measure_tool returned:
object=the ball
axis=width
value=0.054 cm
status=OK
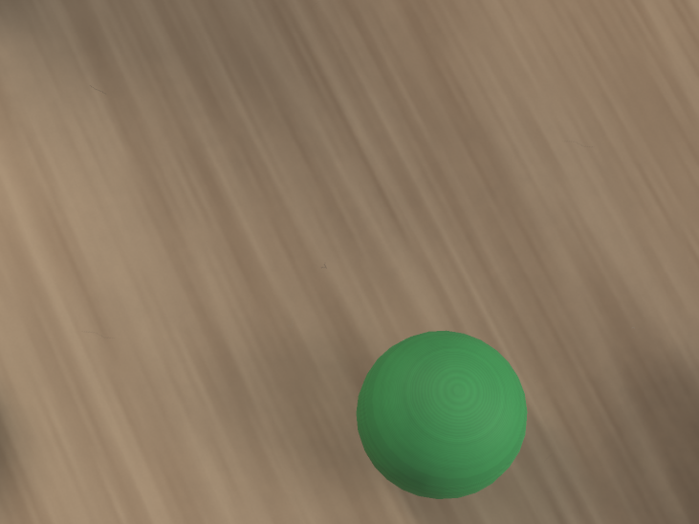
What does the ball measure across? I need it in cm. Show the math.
0.054 cm can't be right, so I'll go by the picture.
Depth ≈ 50.9 cm
Opposite edges: (357, 414), (526, 414)
Apparent size = 526 − 357 = 169 px
Focal length ≈ 1580 px
Physical size = depth × apparent size / focal length = 50.9 × 169 / 1580 = 5.4 cm
